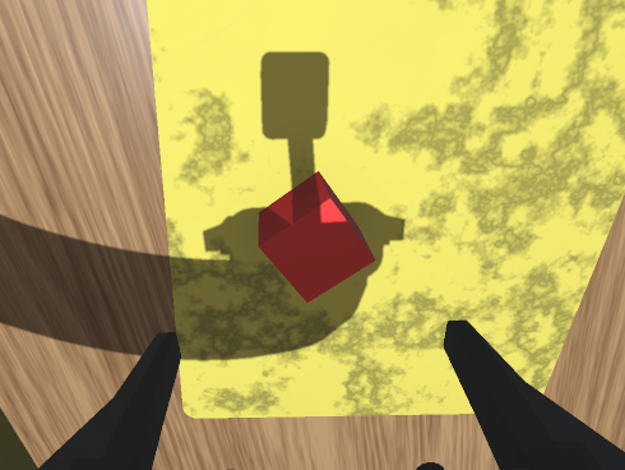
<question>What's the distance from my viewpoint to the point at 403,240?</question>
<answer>Somewhere near 28.6 cm.</answer>
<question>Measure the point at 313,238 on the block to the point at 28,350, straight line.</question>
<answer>approx 23.7 cm</answer>
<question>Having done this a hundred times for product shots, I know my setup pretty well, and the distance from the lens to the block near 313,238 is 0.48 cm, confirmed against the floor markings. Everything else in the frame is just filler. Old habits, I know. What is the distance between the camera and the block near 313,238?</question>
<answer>That 0.48 cm doesn't fit this picture. I'd estimate 22.4 cm.</answer>
